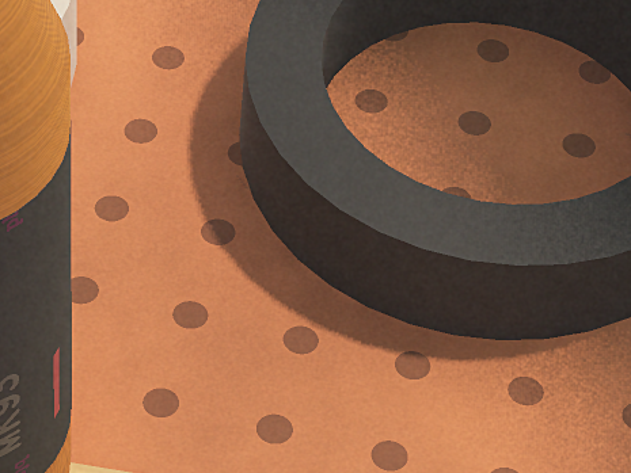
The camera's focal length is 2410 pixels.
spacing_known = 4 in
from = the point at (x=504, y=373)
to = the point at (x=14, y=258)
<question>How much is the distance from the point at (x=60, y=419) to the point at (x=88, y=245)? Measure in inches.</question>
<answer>2.1 in.</answer>
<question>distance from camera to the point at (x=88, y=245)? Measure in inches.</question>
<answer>15 in.</answer>
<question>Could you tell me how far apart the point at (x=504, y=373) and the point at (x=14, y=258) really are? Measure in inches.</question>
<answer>4 in.</answer>
